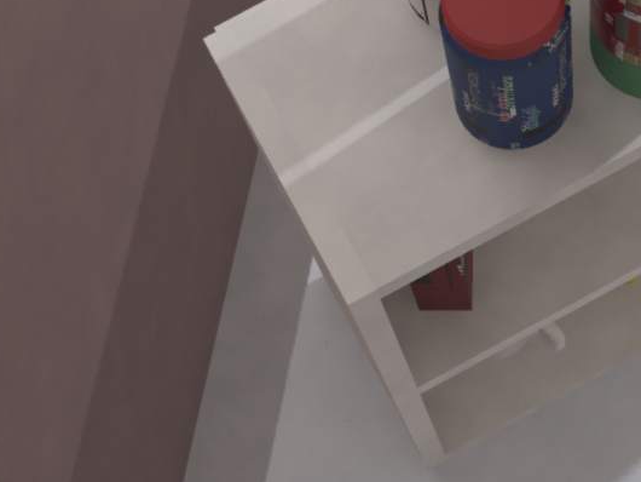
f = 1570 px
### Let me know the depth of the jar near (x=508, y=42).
30.2 in

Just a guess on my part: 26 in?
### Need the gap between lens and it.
30.2 in

